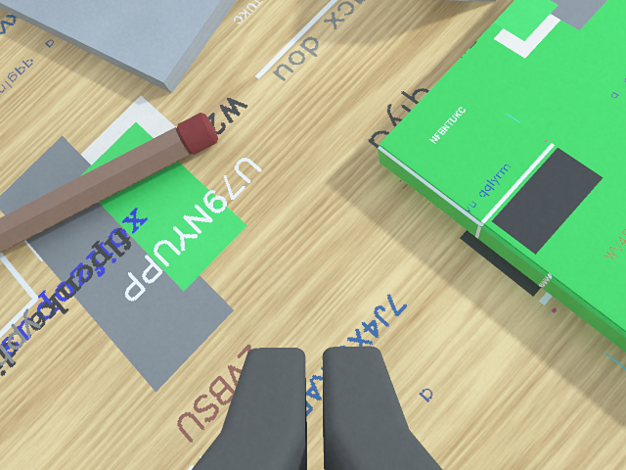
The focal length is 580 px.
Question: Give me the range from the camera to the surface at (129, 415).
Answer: 156 millimeters

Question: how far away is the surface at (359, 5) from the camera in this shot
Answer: 183 millimeters

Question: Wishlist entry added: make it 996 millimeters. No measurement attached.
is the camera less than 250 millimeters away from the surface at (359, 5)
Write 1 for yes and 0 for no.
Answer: 1

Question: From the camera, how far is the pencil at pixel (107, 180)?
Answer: 169 millimeters

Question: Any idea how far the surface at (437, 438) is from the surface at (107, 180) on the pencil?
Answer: 116 millimeters

